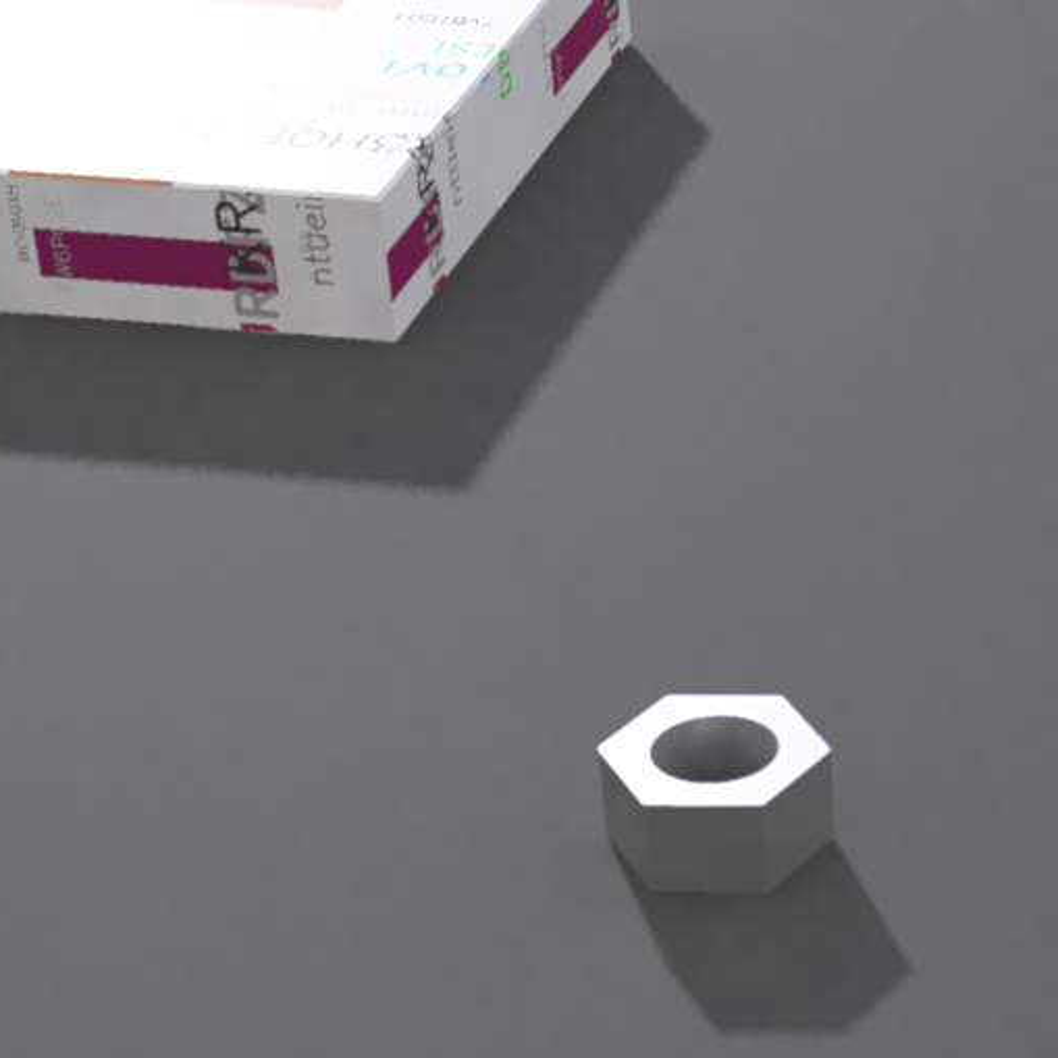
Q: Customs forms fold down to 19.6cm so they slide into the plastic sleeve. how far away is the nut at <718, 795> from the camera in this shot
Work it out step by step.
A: True size ≈ 2.9 cm
Endpoints: (603, 795), (832, 795)
Size in pixels = 832 - 603 = 229 px
Focal length ≈ 3760 px
Depth = focal length × true size / size in pixels = 3760 × 2.9 / 229 = 47.6 cm
